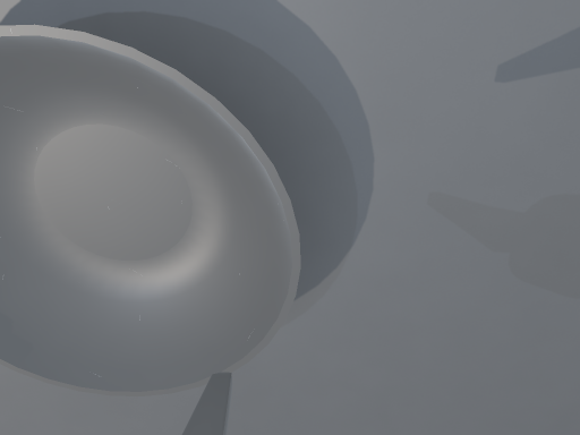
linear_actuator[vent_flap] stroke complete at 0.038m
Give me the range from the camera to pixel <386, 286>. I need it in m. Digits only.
0.253
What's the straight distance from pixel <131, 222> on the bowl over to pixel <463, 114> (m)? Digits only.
0.138
